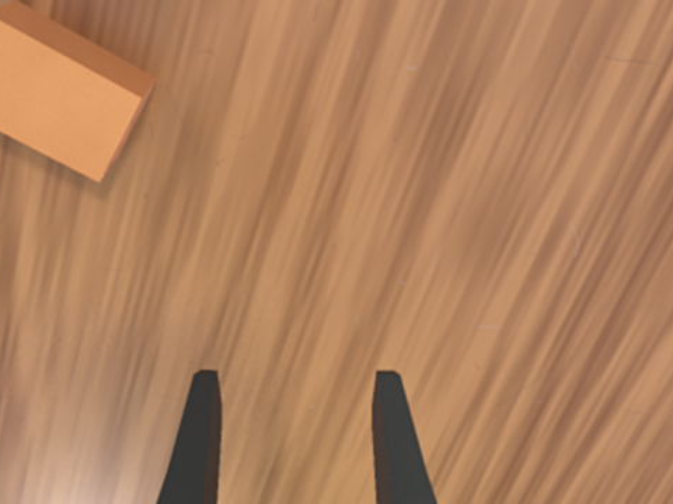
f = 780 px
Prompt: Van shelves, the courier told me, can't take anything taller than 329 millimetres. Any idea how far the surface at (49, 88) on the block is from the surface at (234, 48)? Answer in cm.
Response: 5.5

